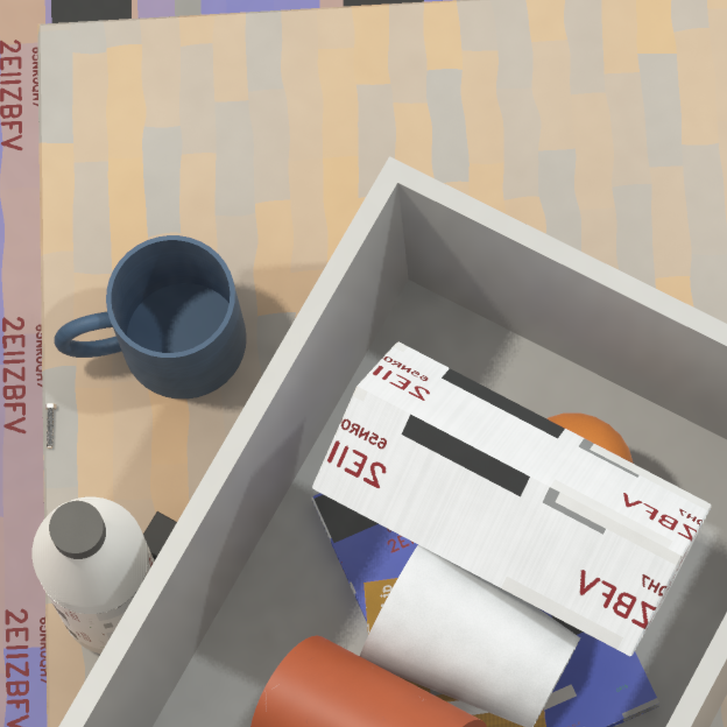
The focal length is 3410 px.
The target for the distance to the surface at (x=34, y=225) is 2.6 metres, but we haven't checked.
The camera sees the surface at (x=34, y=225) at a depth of 3.09 metres.
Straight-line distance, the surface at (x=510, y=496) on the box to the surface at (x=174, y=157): 0.4 metres.
